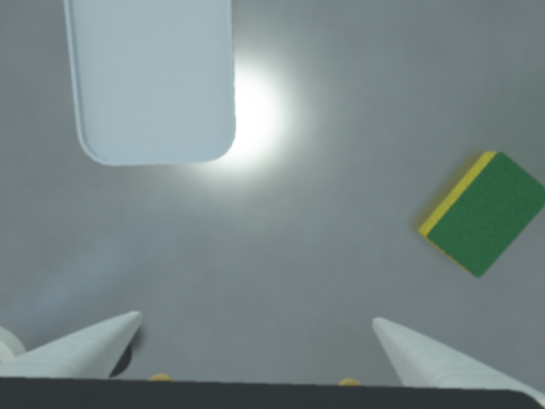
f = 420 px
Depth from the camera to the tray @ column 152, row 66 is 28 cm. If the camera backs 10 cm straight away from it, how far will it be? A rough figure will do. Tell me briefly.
Going by the figure you gave, it's 38 cm.
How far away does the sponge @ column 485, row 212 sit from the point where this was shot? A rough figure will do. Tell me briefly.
Measured from the camera, the sponge @ column 485, row 212 is 28 cm away.
